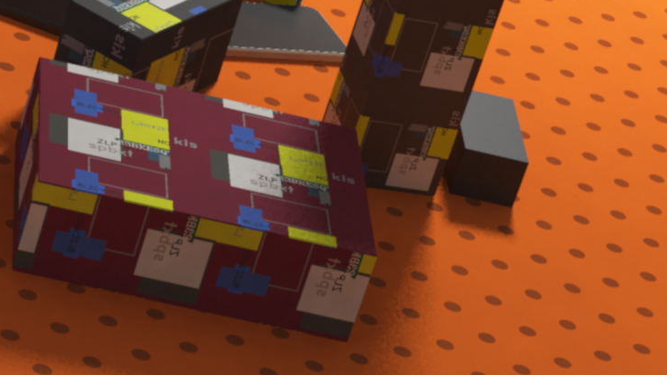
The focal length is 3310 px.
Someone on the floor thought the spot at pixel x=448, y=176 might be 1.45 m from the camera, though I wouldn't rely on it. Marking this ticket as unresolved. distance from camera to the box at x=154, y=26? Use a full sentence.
The depth of the box at x=154, y=26 is 2.13 m.

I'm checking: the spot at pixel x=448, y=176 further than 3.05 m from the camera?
No.

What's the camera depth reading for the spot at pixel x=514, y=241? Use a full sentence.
The z-distance from the camera to the spot at pixel x=514, y=241 is 2.17 m.

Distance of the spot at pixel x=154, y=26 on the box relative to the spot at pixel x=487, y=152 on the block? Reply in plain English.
Straight-line distance, the spot at pixel x=487, y=152 on the block to the spot at pixel x=154, y=26 on the box: 0.24 m.

